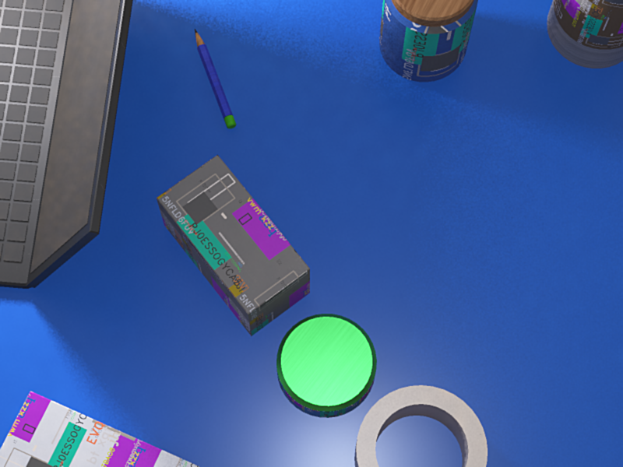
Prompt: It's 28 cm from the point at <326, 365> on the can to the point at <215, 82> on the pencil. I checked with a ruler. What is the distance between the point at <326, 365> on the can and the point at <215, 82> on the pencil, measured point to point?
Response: 28 cm.

